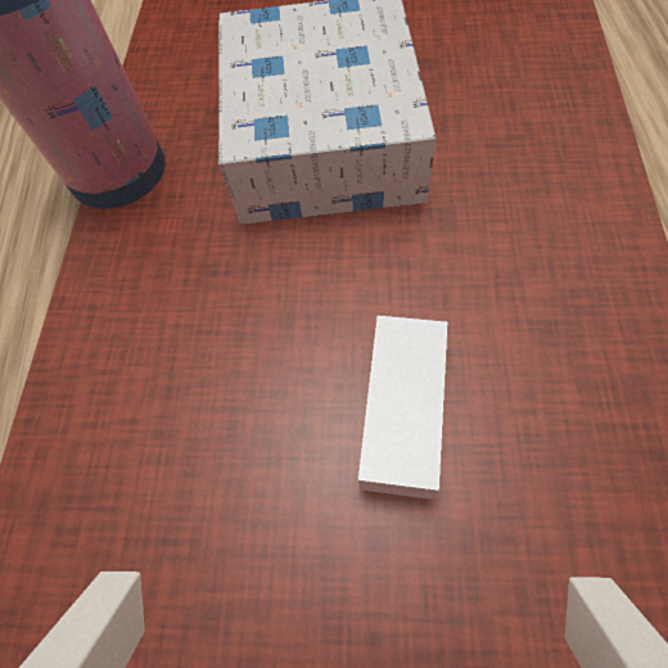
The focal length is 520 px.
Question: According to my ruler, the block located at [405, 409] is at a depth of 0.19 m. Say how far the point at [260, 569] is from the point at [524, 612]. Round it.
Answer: 0.09 m.

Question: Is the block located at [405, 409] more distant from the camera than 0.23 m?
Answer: Nope.

